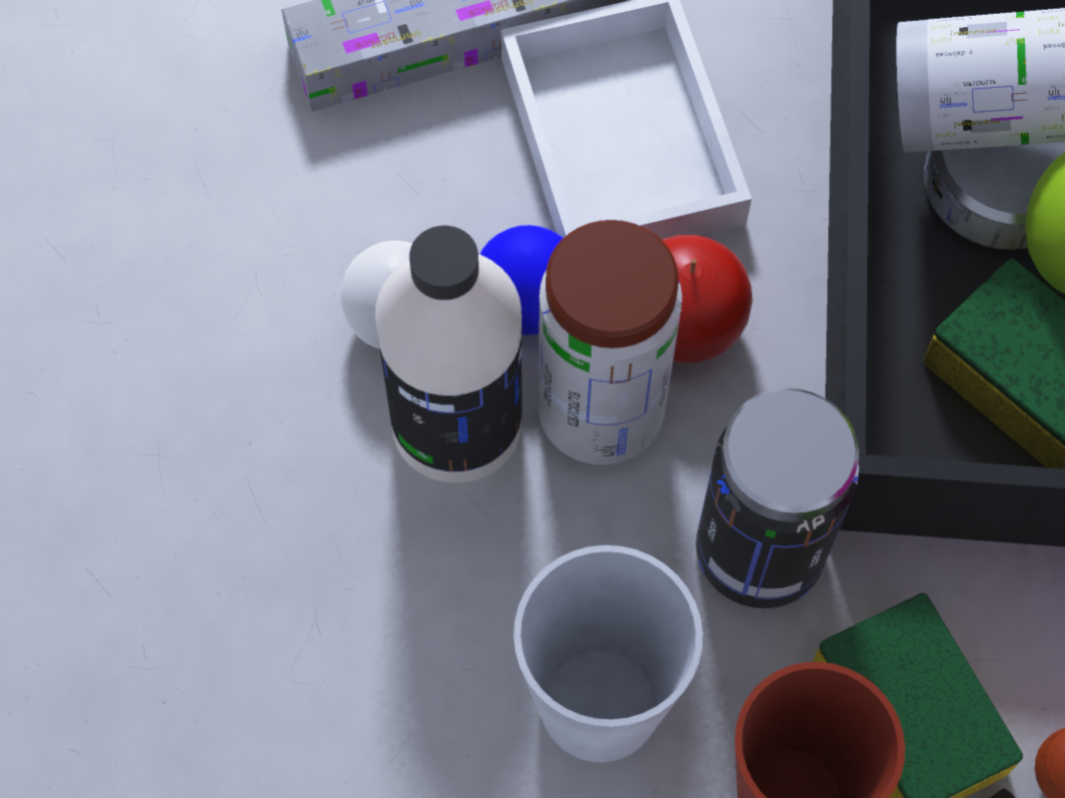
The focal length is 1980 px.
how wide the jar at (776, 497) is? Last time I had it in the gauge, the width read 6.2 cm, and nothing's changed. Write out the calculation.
Actual size = 6.2 cm, as given
No estimate is needed, so the answer is 6.2 cm.
